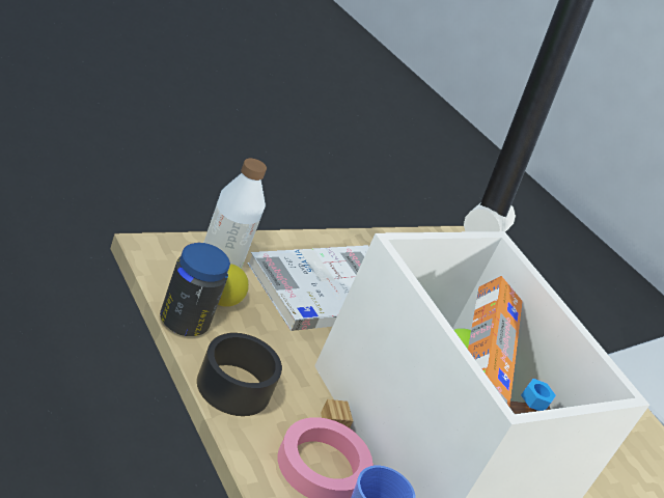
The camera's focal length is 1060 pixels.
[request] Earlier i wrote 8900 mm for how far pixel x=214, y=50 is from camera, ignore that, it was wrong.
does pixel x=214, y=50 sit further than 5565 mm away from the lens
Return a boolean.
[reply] False
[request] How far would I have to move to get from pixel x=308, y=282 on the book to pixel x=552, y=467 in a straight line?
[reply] Approximately 455 mm
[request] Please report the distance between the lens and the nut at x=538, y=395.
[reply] Approximately 1202 mm
